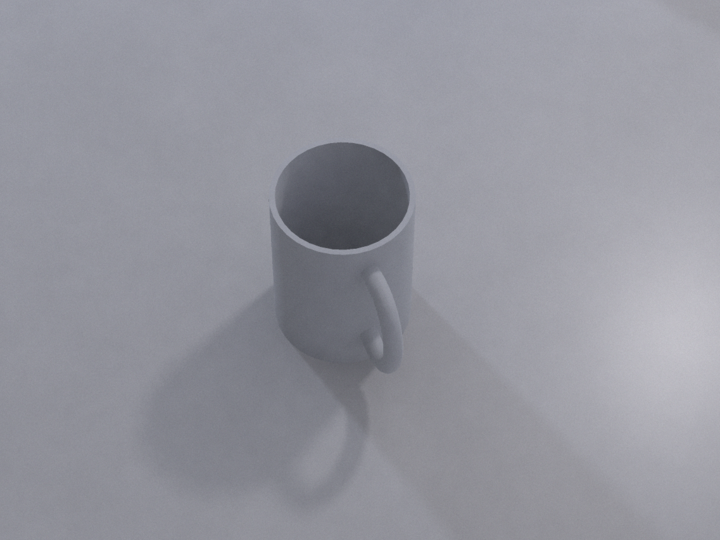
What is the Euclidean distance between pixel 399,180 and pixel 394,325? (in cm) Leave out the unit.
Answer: 8.1
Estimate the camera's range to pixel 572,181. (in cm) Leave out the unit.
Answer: 113.7
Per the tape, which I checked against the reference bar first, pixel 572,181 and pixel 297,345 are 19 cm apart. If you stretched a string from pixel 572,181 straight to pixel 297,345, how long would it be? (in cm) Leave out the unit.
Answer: 19
